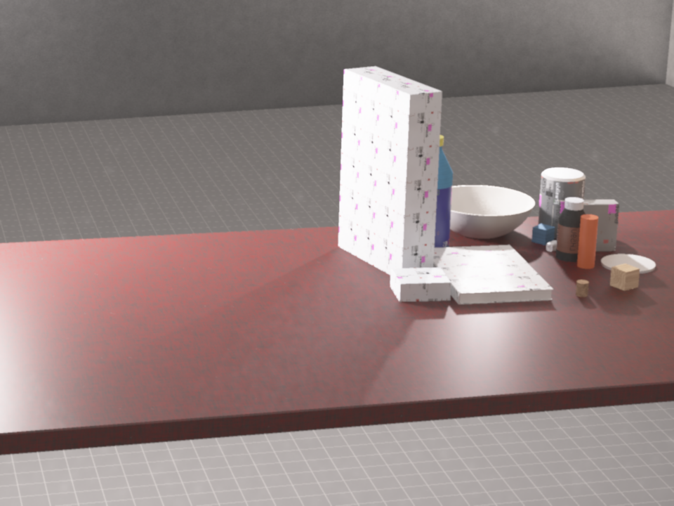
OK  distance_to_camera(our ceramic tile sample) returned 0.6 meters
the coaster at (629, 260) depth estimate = 2.9 meters
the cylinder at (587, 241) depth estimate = 2.8 meters
